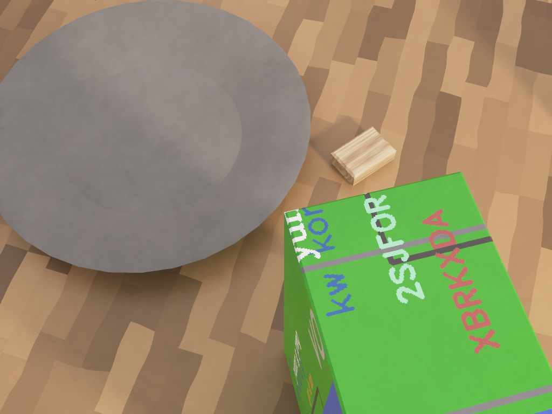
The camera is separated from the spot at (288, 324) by 0.28 m.
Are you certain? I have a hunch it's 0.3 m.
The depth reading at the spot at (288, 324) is 0.28 m.
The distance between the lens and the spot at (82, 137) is 0.41 m.
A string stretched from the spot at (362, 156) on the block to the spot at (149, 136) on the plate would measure 0.14 m.
